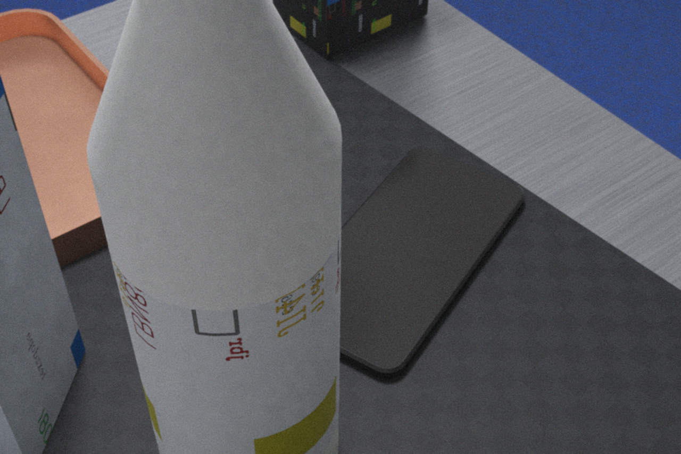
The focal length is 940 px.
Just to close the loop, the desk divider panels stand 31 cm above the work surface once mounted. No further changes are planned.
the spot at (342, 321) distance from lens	46 cm.
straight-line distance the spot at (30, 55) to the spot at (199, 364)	39 cm.
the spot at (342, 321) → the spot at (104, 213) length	20 cm.
